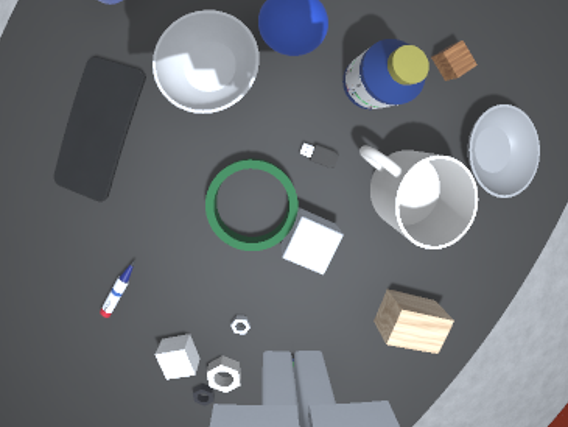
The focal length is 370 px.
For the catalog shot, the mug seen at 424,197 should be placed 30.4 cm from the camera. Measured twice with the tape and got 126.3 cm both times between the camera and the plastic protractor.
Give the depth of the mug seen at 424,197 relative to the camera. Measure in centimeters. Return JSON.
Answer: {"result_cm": 39.7}
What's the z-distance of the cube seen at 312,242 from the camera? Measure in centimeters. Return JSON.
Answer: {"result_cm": 35.8}
